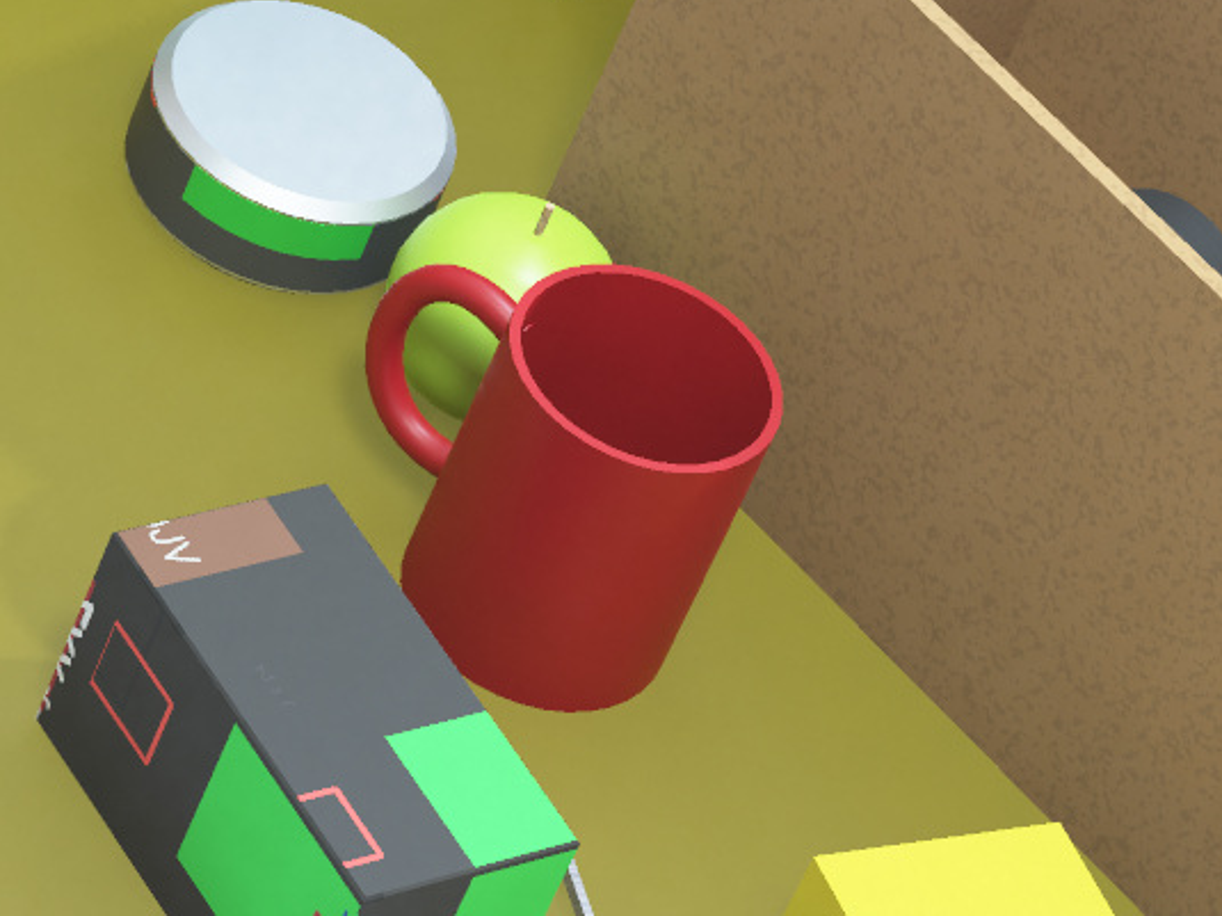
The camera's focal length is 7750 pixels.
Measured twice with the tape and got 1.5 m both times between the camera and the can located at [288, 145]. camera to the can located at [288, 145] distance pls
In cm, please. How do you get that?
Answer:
Distance from the camera = 150.0 cm (from the question)
There's nothing to calculate: the depth is 150.0 cm.
